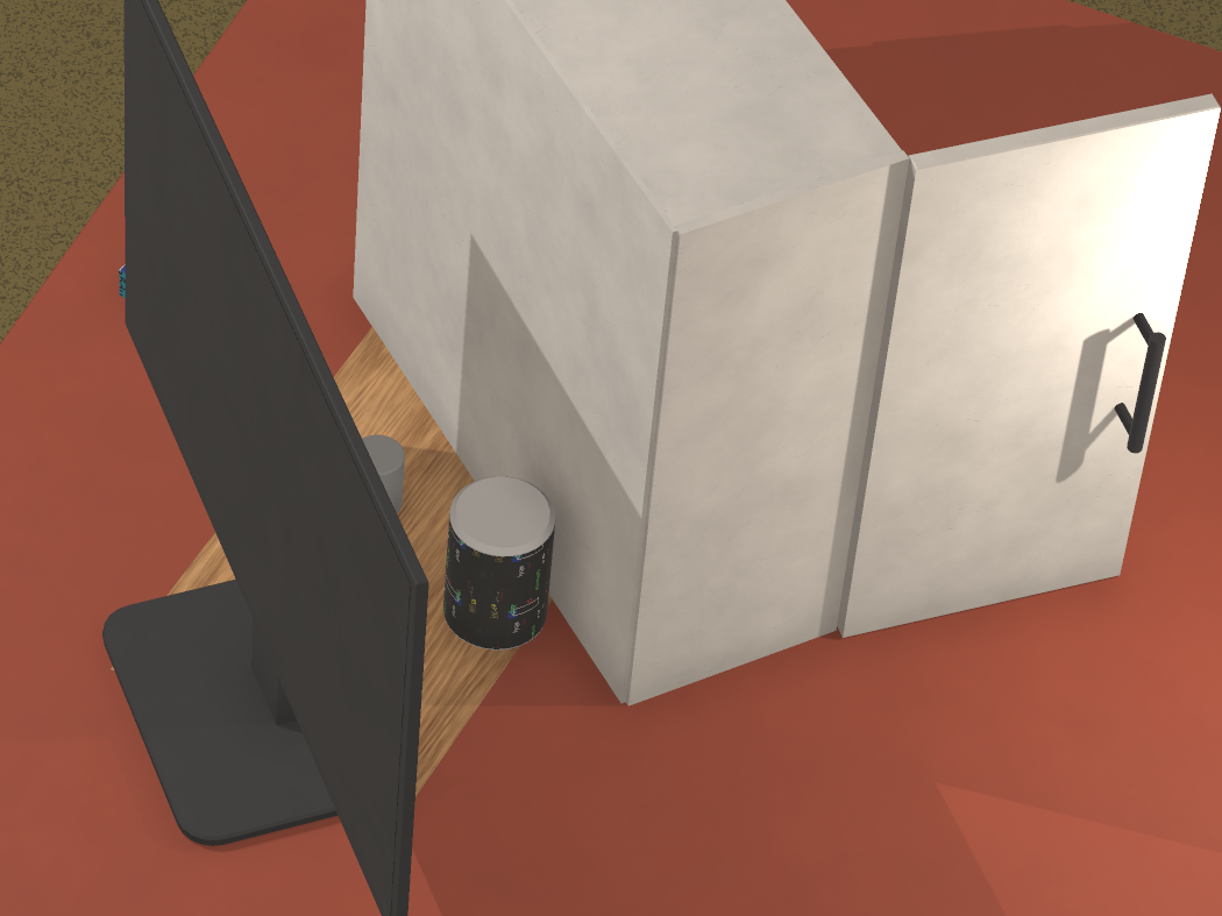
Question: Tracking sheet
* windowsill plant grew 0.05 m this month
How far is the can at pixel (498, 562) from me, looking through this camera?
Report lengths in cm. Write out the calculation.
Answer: Real size ≈ 12.5 cm
Edge pixels: (493, 648), (505, 476)
Apparent size = √((505 - 493)² + (648 - 476)²) = 172 px
Focal length ≈ 5140 px
Depth = focal length · real size / apparent size = 5140 · 12.5 / 172 = 373.5 cm
